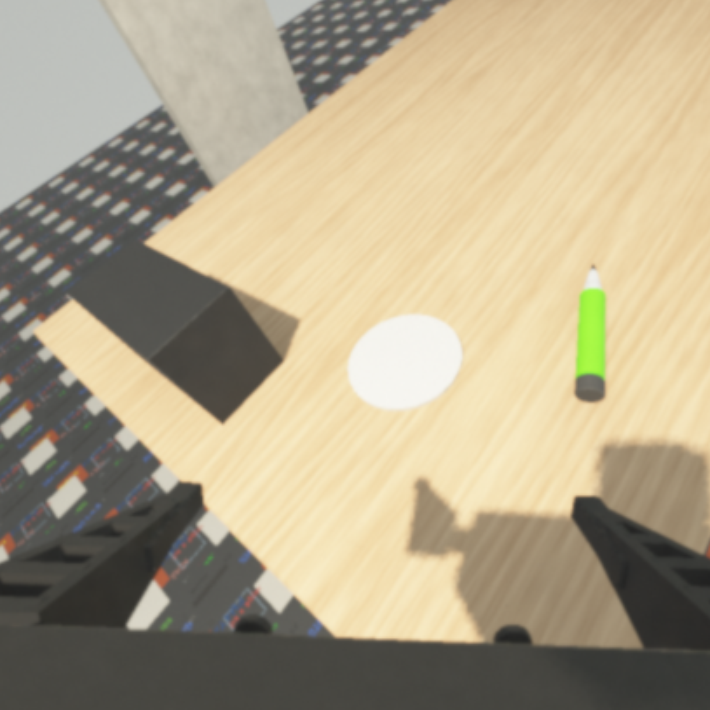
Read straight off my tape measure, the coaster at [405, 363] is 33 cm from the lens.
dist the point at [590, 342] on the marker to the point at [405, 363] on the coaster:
13 cm
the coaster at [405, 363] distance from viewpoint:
33 cm
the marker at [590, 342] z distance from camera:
27 cm
